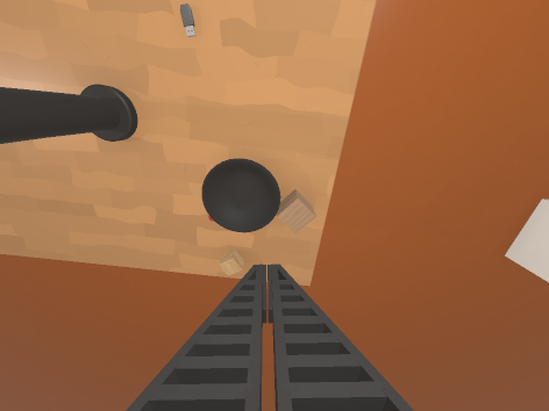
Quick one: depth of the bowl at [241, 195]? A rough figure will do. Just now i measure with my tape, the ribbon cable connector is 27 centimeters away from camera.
42 centimeters
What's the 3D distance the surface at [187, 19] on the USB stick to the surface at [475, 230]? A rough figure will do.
170 centimeters
